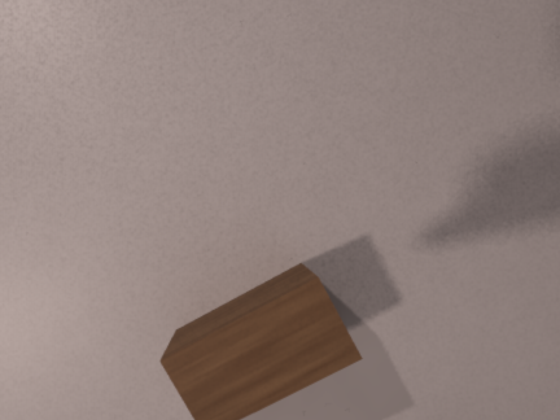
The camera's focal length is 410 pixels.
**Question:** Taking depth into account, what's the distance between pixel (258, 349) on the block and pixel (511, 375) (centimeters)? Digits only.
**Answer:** 14.7

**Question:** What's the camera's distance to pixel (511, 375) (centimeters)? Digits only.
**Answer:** 23.2

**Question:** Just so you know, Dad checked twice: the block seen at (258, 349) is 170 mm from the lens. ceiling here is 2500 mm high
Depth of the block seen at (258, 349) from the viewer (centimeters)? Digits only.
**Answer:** 17

